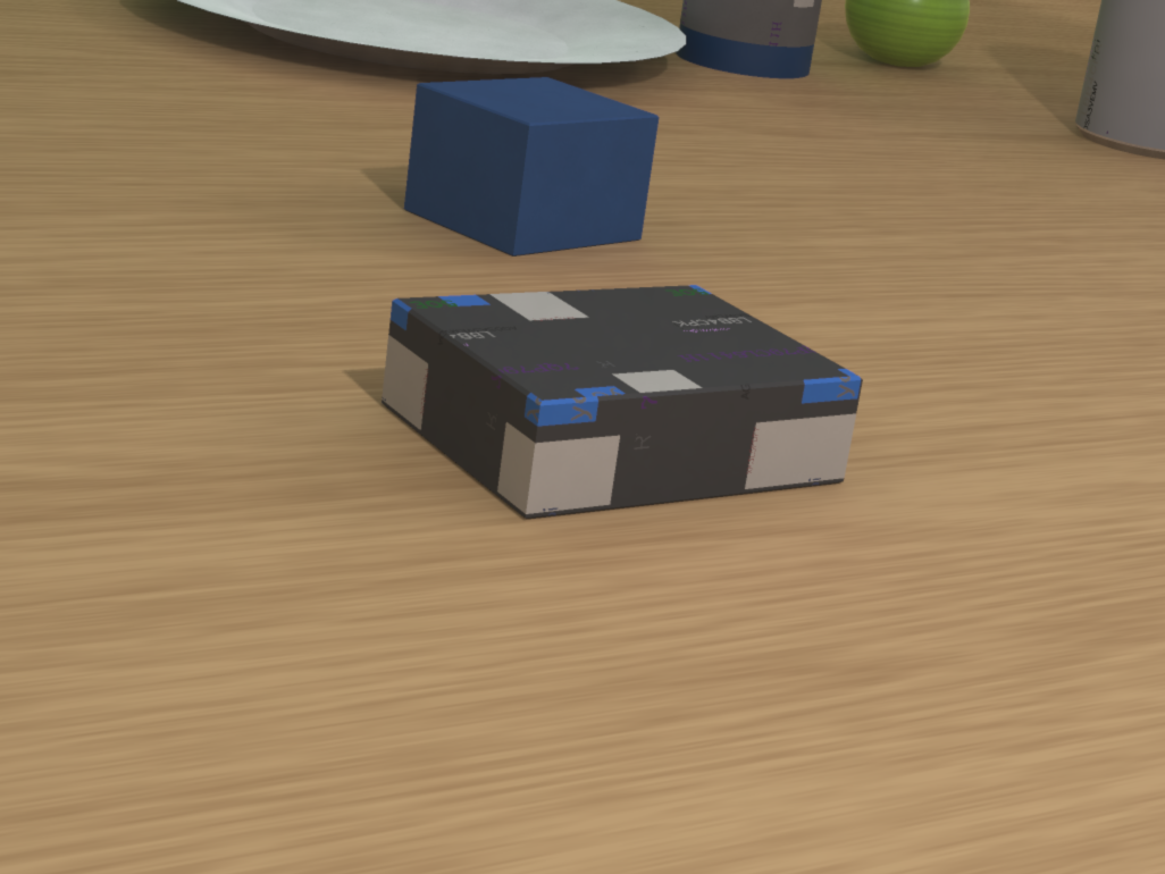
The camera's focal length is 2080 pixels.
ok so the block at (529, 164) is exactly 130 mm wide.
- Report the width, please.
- The block at (529, 164) measures 130 mm across.
